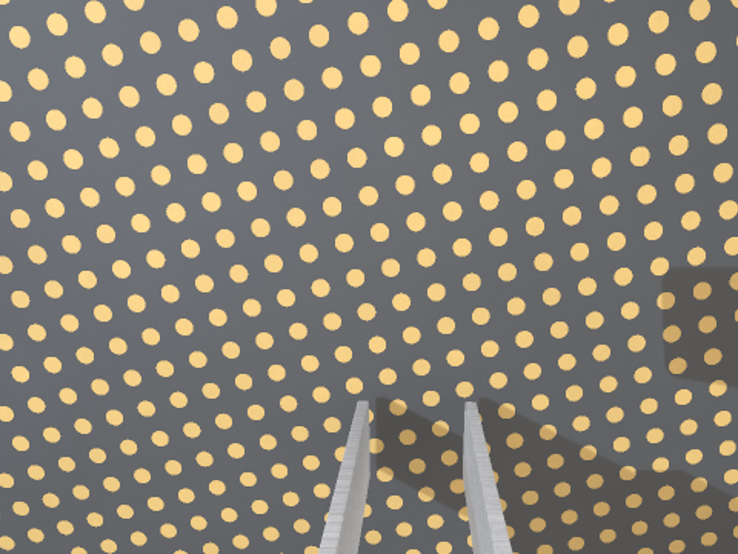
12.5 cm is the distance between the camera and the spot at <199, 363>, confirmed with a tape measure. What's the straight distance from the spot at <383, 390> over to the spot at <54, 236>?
8.8 cm
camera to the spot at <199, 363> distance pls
12.5 cm
